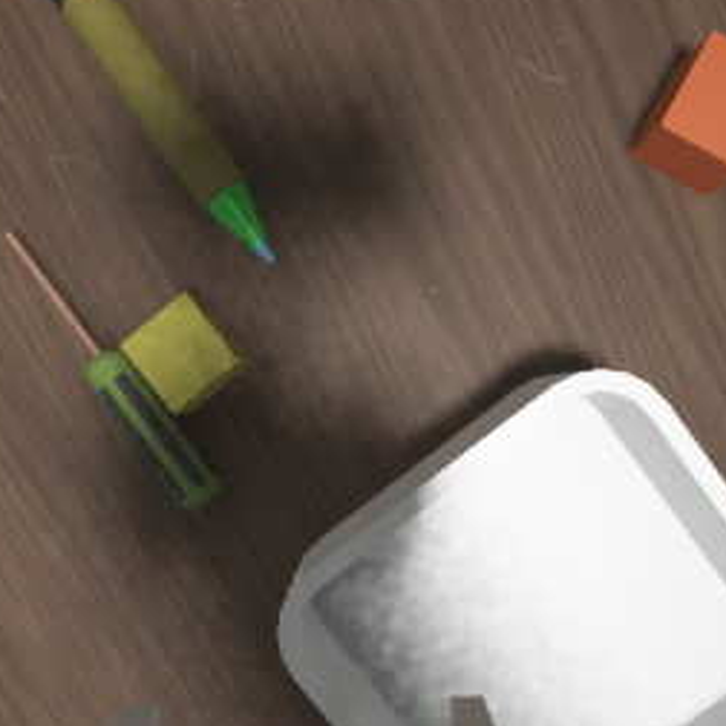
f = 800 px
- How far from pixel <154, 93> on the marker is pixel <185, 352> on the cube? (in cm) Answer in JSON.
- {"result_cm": 8.2}
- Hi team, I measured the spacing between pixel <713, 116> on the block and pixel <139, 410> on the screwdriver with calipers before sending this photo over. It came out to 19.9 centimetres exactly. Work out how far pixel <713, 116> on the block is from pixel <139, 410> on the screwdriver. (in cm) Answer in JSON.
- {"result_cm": 19.9}
